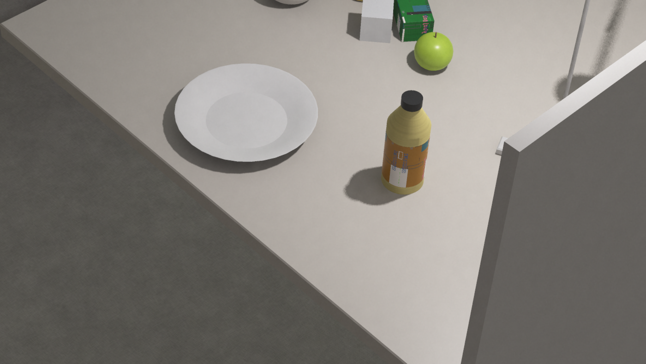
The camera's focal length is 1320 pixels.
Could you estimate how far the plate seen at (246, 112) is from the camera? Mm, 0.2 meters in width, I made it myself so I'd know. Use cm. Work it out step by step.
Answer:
Real span = 20.0 cm (from the question)
Endpoints: (174, 112), (317, 112)
Span in the image = 317 - 174 = 143 px
Distance = focal length * real span / span in the image = 1320 * 20.0 / 143 = 184.6 cm
